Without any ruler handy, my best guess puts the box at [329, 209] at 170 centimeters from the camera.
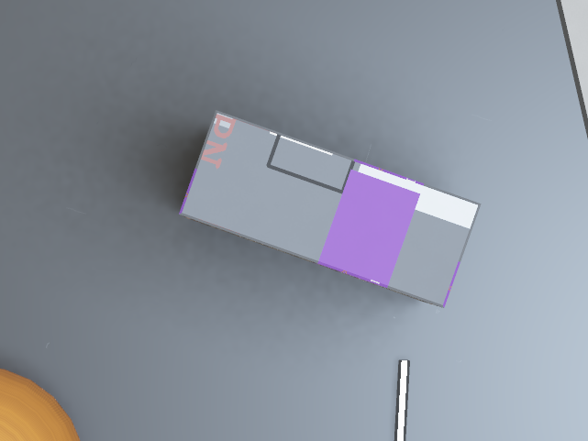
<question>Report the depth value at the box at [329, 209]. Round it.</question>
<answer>124 centimeters</answer>
